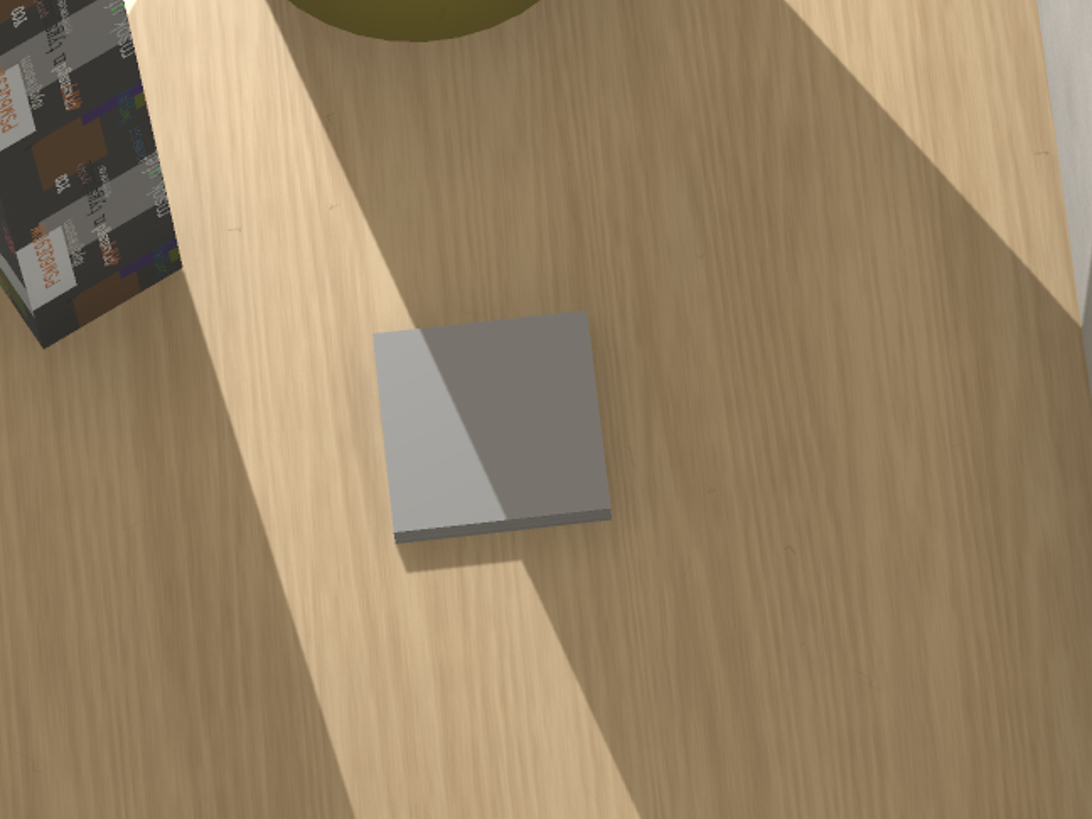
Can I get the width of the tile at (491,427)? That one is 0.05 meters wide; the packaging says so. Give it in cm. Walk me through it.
Actual size ≈ 5.0 cm, as given
There's nothing to calculate: the width is 5.0 cm.
